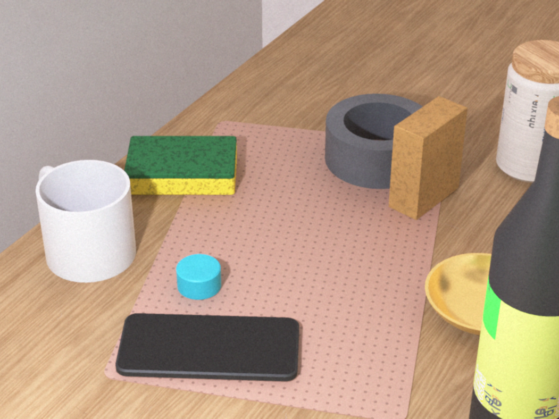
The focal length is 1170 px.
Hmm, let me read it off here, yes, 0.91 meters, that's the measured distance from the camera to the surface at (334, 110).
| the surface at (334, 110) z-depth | 0.91 meters |
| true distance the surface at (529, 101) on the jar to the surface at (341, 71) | 0.22 meters |
